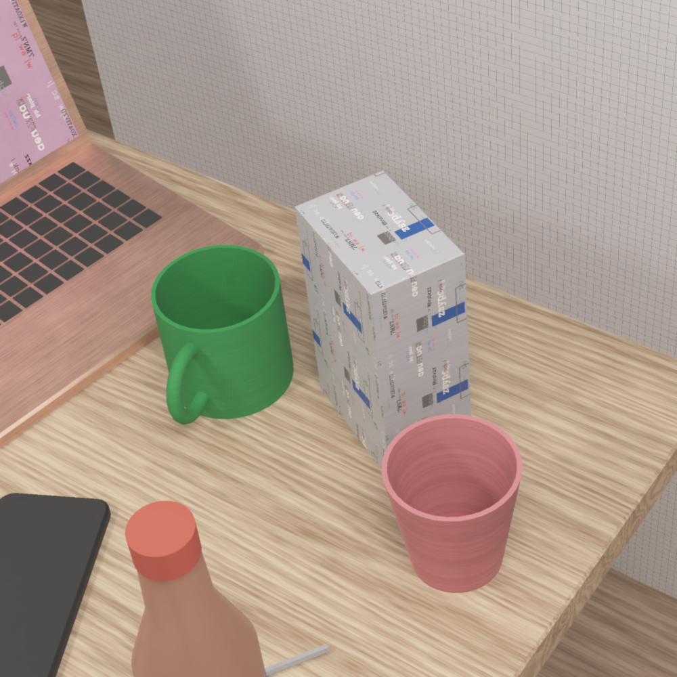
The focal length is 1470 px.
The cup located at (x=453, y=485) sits 88cm from the camera.
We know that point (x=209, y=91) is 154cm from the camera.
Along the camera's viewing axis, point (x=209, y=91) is 154cm out.
